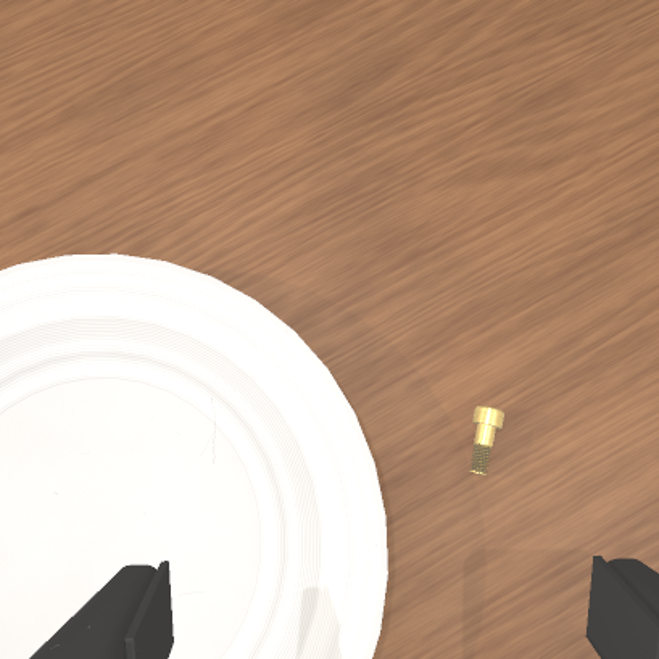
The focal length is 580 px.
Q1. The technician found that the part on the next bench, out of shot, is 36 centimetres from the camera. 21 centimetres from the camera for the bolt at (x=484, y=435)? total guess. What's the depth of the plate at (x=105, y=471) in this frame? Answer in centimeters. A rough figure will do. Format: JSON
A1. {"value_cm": 25}

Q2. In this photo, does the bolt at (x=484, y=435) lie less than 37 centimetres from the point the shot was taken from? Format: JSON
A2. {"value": true}

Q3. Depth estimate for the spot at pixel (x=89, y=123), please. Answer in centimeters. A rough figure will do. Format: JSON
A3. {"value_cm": 29}

